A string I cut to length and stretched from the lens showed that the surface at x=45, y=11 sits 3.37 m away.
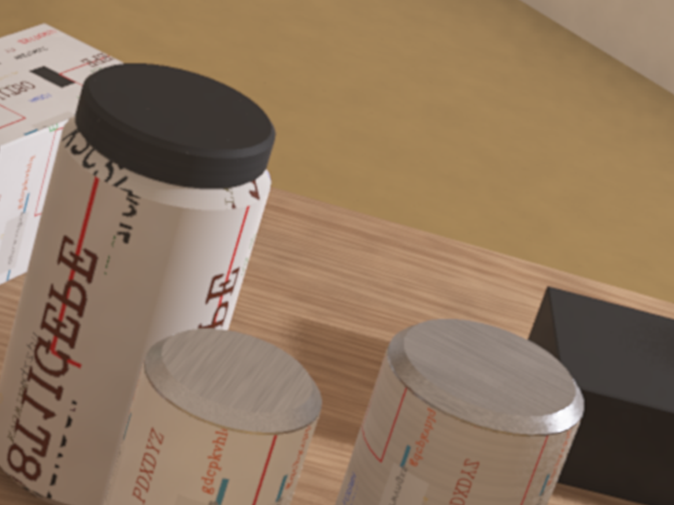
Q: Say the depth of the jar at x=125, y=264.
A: The camera is 0.781 m from the jar at x=125, y=264.
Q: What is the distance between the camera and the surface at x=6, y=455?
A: That's 0.828 m.
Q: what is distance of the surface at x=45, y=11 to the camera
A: The camera is 3.37 m from the surface at x=45, y=11.
